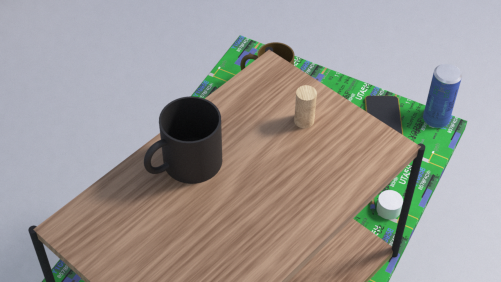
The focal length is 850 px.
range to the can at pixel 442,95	1.61 metres
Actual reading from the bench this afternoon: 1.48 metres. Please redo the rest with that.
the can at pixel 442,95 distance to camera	1.48 metres
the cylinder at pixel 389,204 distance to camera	1.4 metres
